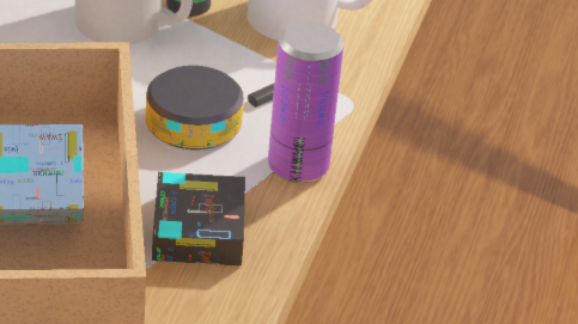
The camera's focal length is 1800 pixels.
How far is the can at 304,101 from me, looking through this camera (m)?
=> approx. 1.46 m
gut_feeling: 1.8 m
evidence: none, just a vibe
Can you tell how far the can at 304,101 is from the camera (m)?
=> approx. 1.46 m
